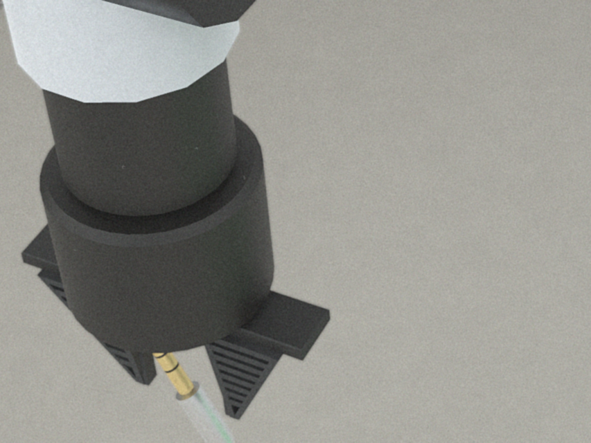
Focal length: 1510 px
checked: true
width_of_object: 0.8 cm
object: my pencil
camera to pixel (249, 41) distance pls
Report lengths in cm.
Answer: ~258 cm
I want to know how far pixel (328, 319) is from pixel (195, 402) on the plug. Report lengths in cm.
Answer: ~8.1 cm
